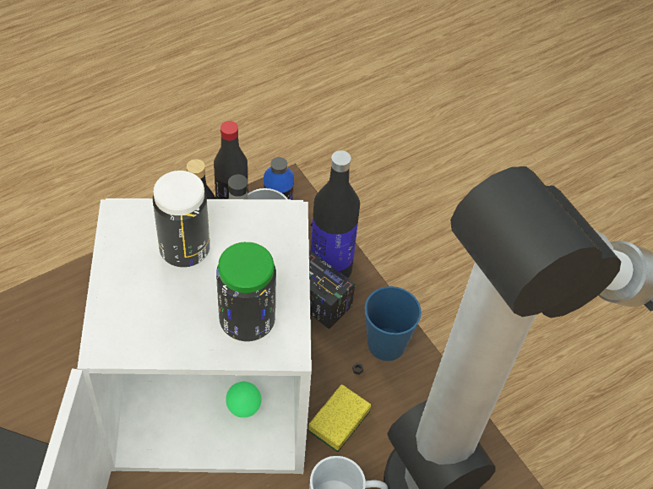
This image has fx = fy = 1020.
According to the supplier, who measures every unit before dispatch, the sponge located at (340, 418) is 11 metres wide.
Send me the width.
That 11 metres doesn't fit this picture. I'd estimate 0.06 metres.
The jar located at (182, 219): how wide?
Just about 0.07 metres.
